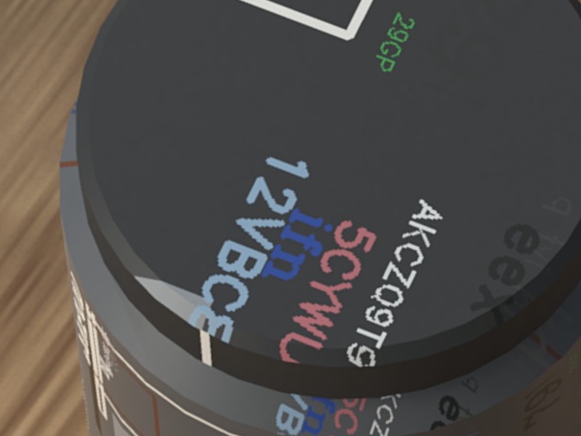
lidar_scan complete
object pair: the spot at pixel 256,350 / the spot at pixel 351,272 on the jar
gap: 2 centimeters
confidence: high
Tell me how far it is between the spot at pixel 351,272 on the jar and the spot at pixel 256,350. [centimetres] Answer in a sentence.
That's given as 2 centimeters.
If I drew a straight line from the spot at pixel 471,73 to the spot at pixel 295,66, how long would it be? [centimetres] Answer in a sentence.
I get 3 centimeters.
